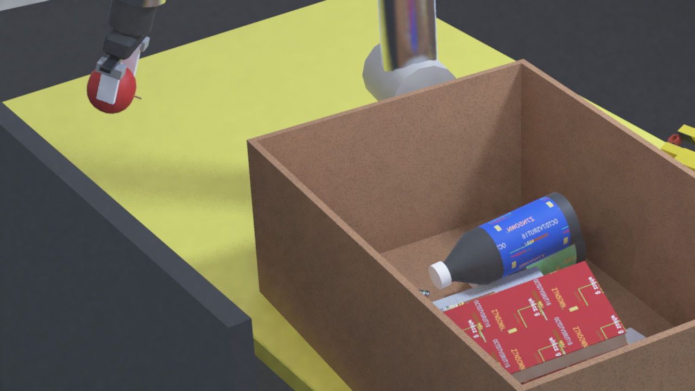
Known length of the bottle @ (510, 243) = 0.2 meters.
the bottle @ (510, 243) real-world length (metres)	0.2
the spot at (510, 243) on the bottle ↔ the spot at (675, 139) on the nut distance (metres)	0.4
